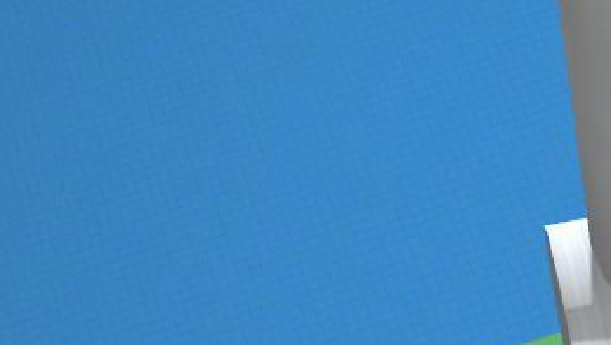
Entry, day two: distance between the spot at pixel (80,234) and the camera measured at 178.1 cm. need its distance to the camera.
178.1 cm
